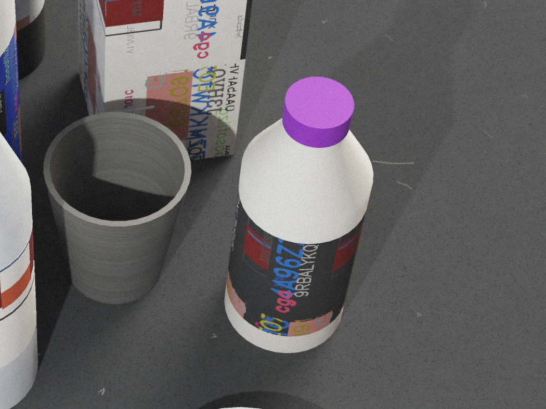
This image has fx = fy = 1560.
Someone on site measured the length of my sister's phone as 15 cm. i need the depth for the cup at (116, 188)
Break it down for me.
Actual size ≈ 9.6 cm
Edges: (103, 112), (147, 293)
Size in pixels = √((147 - 103)² + (293 - 112)²) = 186 px
Depth = focal length · actual size / size in pixels = 1560 · 9.6 / 186 = 80.5 cm
